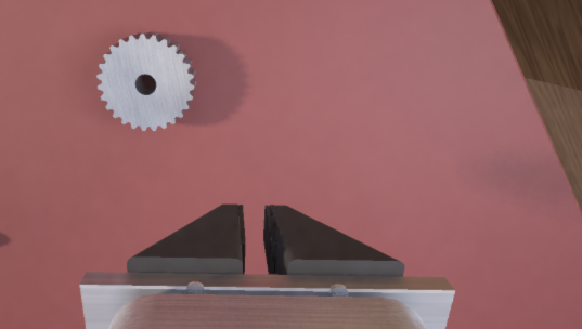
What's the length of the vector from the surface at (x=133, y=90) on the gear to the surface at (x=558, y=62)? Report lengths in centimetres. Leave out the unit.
87.4
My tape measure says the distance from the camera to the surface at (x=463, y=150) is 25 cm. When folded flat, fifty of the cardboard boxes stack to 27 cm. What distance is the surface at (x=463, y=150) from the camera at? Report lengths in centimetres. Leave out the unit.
25
